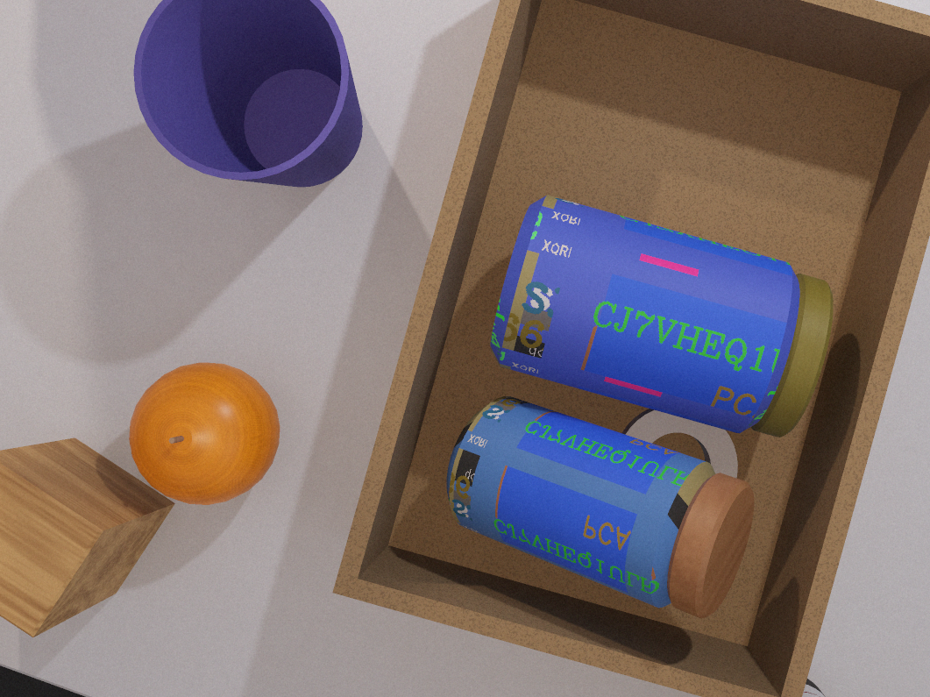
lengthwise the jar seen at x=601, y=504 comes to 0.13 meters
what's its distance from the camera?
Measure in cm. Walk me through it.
Actual size ~ 13.0 cm (your figure)
Edges: (450, 457), (742, 554)
Size in pixels = sqrt((742 - 450)**2 + (554 - 457)**2) = 308 px
Focal length ~ 980 px
Distance from the camera = focal length * actual size / size in pixels = 980 * 13.0 / 308 = 41.4 cm
